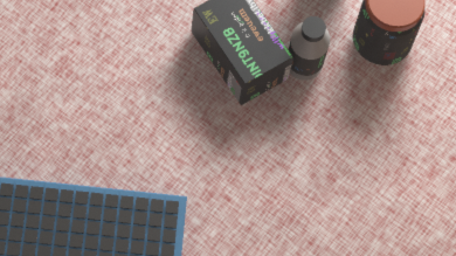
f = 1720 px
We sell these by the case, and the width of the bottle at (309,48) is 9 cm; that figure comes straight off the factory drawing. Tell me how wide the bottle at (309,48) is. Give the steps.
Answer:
True span ≈ 9.0 cm (given)
No estimate is needed, so the answer is 9.0 cm.
